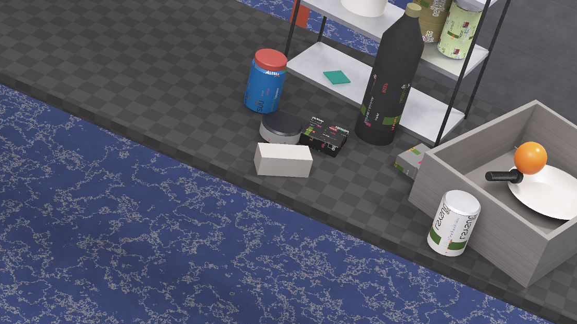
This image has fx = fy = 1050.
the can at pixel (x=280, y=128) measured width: 0.08 m
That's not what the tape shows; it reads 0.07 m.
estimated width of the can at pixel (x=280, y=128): 0.07 m
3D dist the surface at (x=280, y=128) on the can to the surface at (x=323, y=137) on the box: 0.08 m
